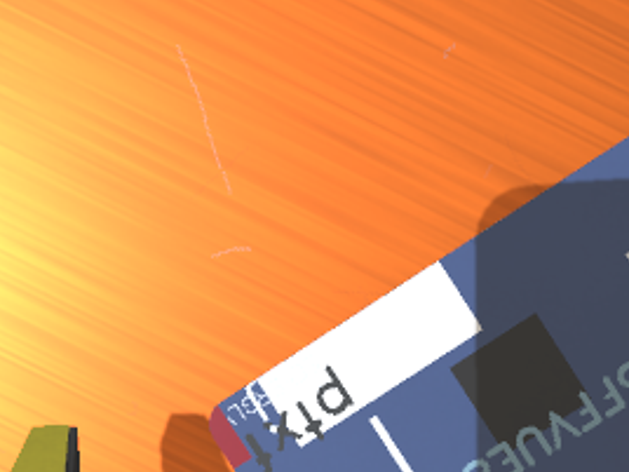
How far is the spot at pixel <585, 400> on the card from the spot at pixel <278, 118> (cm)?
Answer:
The straight-line distance between the spot at pixel <585, 400> on the card and the spot at pixel <278, 118> is 5.3 cm.
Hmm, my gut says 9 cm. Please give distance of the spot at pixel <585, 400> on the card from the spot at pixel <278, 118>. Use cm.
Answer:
The spot at pixel <585, 400> on the card and the spot at pixel <278, 118> are 5.3 cm apart.
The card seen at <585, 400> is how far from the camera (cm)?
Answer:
The distance from the camera to the card seen at <585, 400> is 14.5 cm.
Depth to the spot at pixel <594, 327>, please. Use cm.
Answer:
The depth at the spot at pixel <594, 327> is 14.5 cm.
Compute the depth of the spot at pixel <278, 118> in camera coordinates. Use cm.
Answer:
In camera coordinates, the spot at pixel <278, 118> has a depth of 14.3 cm.
